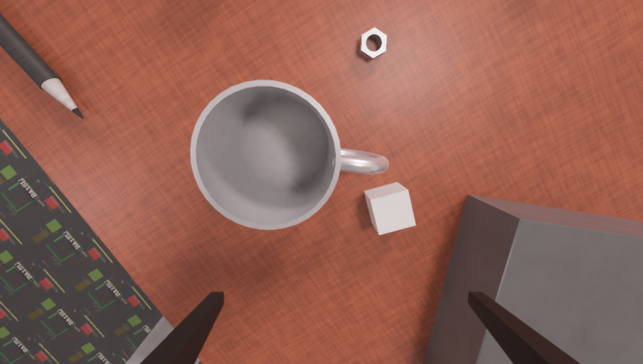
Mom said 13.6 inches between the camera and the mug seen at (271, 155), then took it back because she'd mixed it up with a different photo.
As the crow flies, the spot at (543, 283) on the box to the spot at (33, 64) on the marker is 16 inches.
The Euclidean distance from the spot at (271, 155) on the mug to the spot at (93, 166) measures 6 inches.
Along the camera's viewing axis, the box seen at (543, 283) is 8 inches out.
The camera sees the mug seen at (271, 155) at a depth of 9.8 inches.
